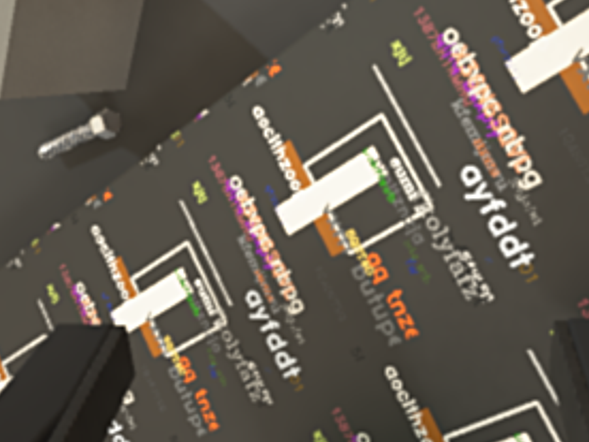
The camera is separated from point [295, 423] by 156 millimetres.
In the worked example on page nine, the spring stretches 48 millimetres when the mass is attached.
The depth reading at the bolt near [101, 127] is 183 millimetres.
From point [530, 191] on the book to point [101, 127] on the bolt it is 109 millimetres.
